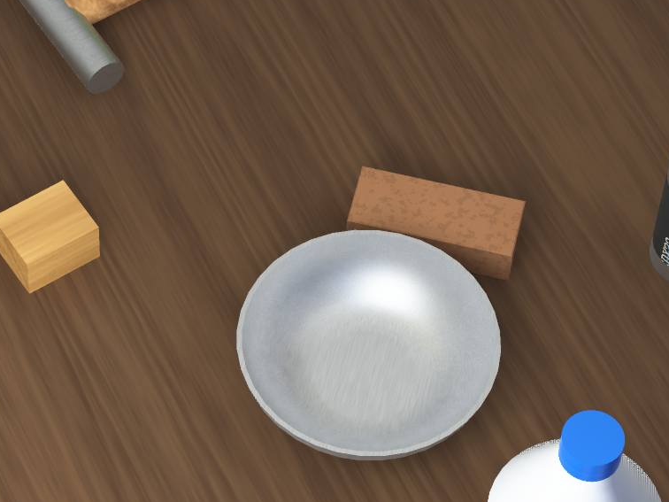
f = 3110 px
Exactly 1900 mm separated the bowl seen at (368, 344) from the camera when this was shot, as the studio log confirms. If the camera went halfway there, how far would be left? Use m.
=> That would be 0.95 m.
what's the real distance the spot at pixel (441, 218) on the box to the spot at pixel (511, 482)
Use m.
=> Straight line: 0.39 m.
